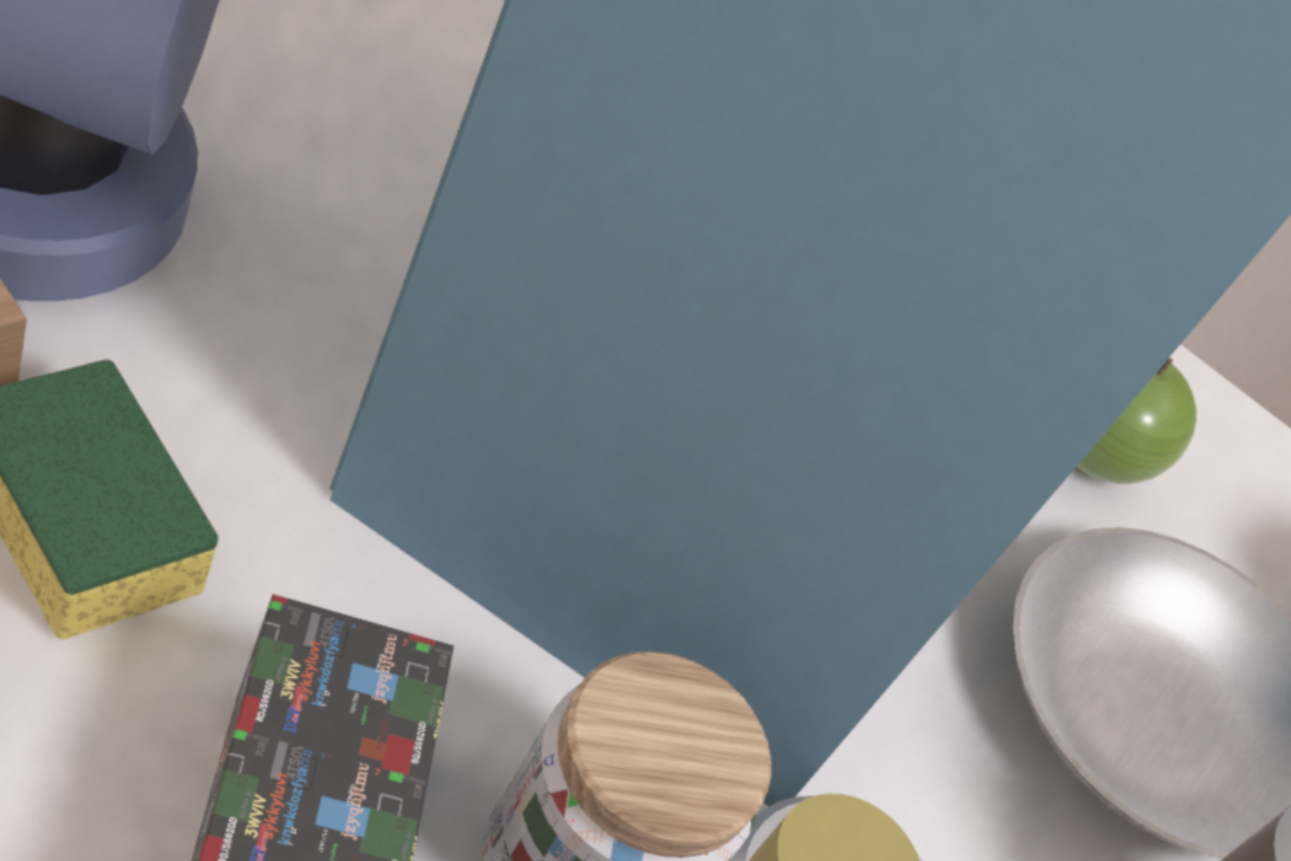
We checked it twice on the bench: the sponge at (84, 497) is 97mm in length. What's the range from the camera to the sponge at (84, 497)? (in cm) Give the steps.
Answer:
Real size = 9.7 cm, as given
Edge pixels: (24, 381), (150, 610)
Size in the image = √((150 − 24)² + (610 − 381)²) = 261 px
Focal length ≈ 1860 px
Distance from the camera = focal length × real size ÷ size in the image = 1860 × 9.7 ÷ 261 = 69.1 cm
